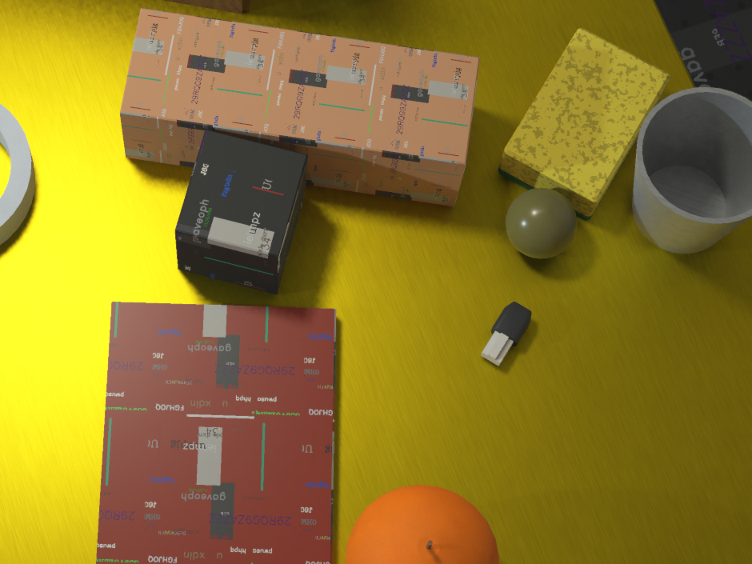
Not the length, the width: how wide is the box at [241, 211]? ~0.063 m
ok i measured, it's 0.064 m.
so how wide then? 0.064 m
